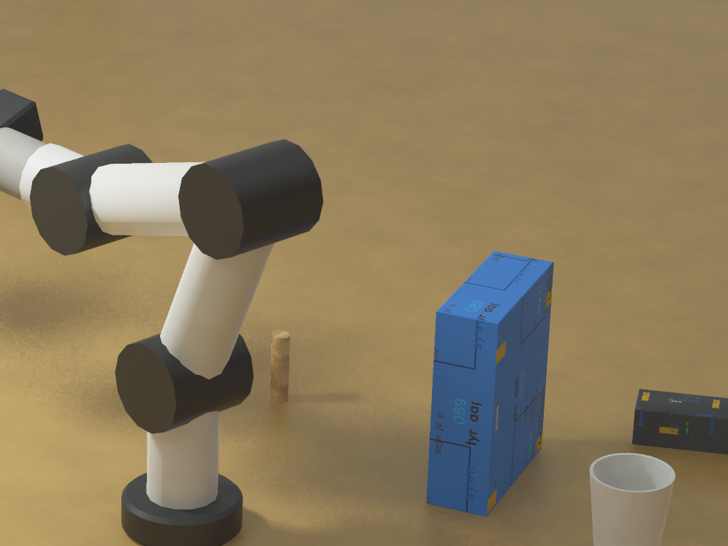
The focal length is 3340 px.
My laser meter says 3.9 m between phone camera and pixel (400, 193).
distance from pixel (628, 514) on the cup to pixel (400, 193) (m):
0.95
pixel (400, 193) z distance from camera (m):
3.9
